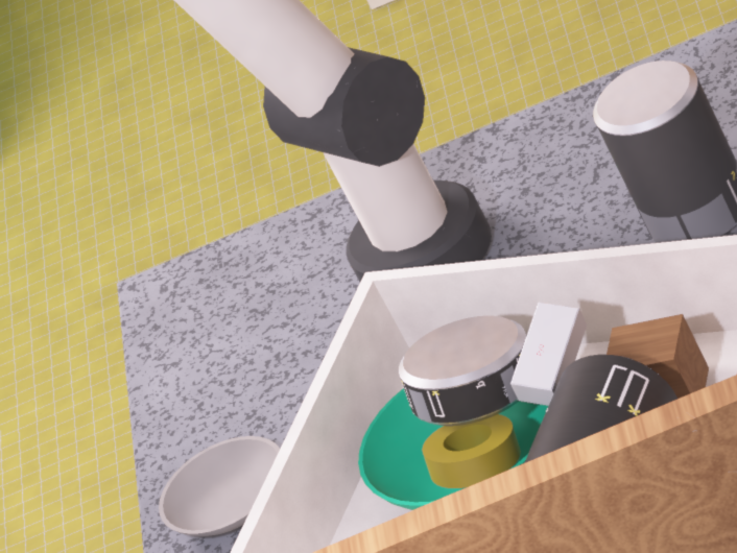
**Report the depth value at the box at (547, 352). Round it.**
8 ft

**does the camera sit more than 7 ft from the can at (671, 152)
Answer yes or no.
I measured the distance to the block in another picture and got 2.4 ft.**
yes

